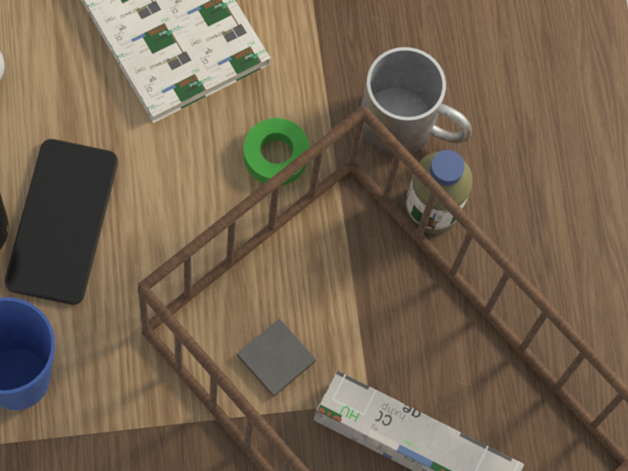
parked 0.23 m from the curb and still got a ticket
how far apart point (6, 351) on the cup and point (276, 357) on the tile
They're about 0.25 m apart.

